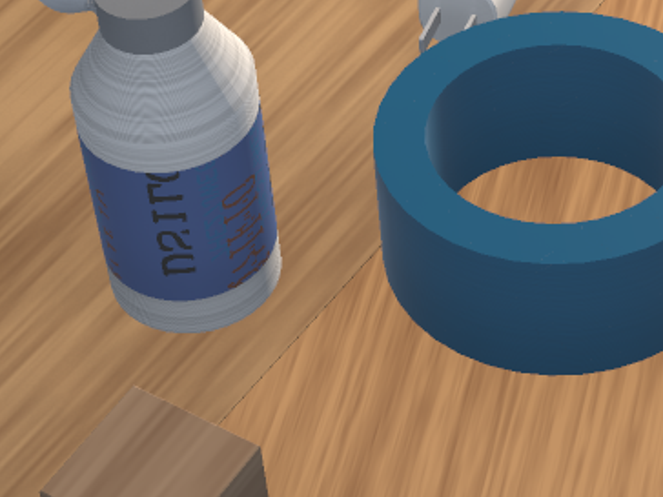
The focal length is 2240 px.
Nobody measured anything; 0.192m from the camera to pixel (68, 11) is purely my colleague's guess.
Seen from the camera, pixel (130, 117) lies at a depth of 0.625m.
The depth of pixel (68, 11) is 0.783m.
